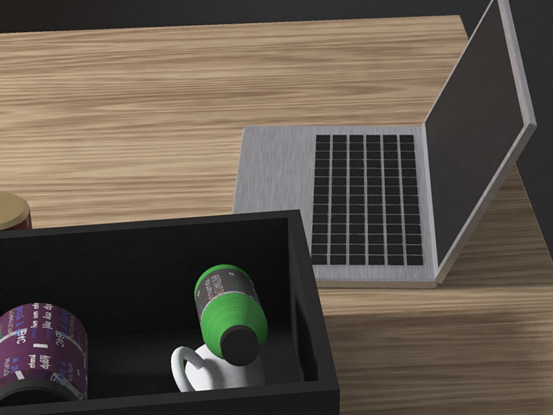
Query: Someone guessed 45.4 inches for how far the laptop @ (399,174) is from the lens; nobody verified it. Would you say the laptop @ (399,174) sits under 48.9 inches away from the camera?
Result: No.
